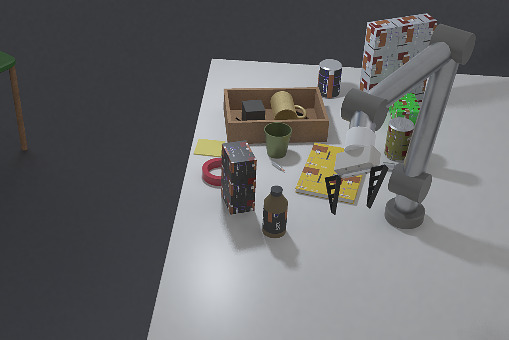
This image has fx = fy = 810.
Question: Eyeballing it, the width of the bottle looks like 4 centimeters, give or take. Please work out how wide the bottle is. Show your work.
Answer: Depth ≈ 203.0 cm
Opposite edges: (263, 211), (287, 212)
Apparent span = √((287 - 263)² + (212 - 211)²) = 24 px
Real span = depth · apparent span / focal length = 203.0 · 24 / 810 = 6.0 cm
